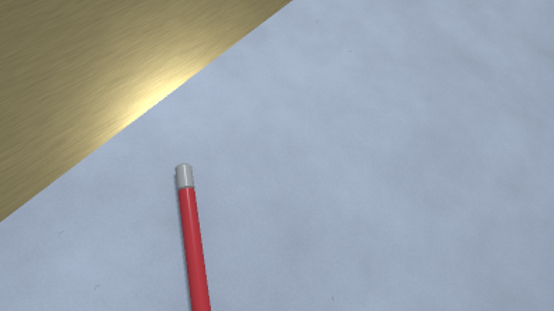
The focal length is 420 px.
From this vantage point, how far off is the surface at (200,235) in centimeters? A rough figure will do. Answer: 18
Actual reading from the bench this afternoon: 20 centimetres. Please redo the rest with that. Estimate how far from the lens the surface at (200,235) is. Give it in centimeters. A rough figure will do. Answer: 20
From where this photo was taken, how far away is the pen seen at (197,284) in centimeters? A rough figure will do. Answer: 19
